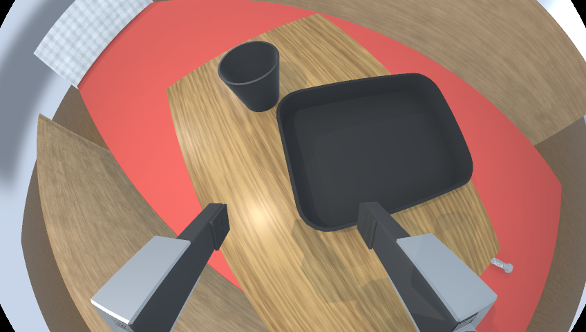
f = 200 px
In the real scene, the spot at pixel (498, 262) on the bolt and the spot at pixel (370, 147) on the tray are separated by 34 cm, point to point.
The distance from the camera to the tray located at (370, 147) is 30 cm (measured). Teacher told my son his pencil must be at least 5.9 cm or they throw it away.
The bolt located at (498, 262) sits 20 cm from the camera.
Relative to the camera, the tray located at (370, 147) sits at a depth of 30 cm.
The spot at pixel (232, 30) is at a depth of 43 cm.
